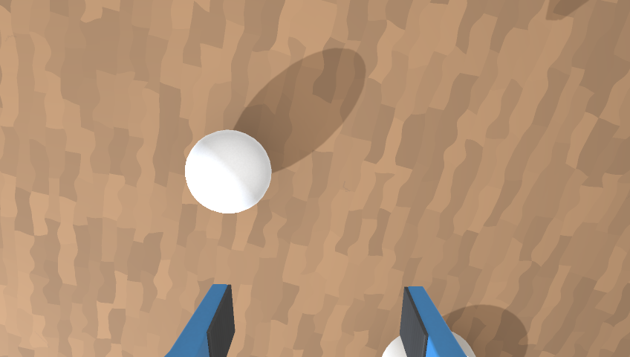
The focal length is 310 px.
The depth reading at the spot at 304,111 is 17 centimeters.
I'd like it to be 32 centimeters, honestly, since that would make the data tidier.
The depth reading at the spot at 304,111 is 17 centimeters.
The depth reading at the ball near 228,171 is 14 centimeters.
